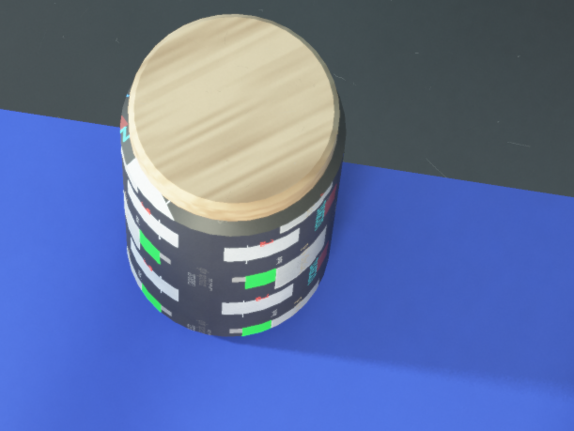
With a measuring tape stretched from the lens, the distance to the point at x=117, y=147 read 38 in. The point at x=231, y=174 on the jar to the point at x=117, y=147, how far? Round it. Approx. 5 in.
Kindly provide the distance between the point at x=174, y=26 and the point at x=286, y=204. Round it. Approx. 32 in.
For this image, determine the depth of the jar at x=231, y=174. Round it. Approx. 33 in.
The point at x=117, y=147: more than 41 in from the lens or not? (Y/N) N.
